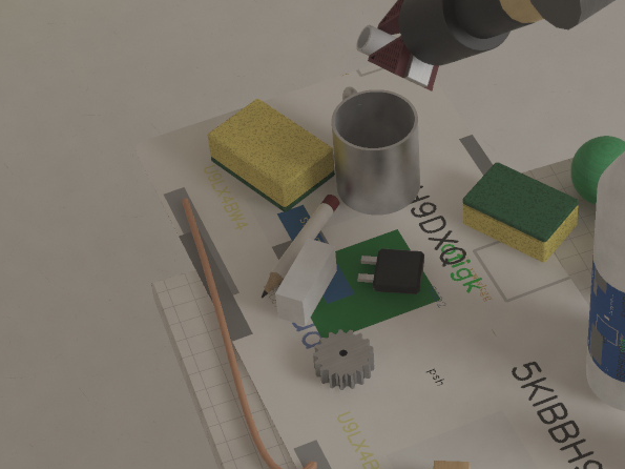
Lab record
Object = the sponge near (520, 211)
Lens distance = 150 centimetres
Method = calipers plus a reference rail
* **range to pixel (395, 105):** 154 centimetres
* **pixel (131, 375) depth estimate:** 233 centimetres
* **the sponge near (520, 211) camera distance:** 150 centimetres
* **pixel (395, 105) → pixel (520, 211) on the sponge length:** 13 centimetres
